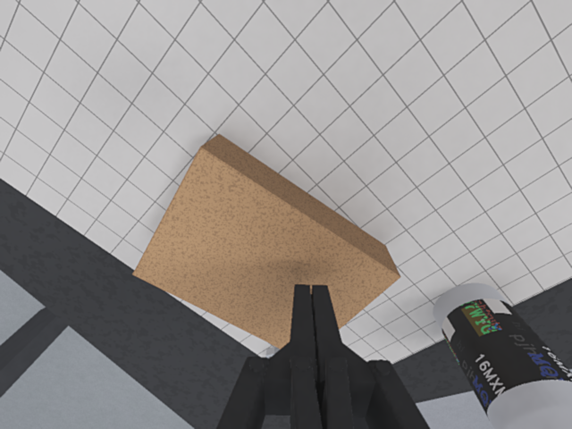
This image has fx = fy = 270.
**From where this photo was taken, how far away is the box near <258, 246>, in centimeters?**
Roughly 14.4 cm

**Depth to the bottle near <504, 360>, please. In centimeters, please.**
Roughly 14.2 cm

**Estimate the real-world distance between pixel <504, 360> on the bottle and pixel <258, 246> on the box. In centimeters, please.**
Roughly 14.2 cm

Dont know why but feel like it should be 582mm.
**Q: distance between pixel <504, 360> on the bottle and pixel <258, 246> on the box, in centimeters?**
Roughly 14.2 cm

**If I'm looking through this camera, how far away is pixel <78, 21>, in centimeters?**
Roughly 13.1 cm

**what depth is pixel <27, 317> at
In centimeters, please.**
Roughly 159.4 cm

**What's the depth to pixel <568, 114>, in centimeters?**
Roughly 13.7 cm

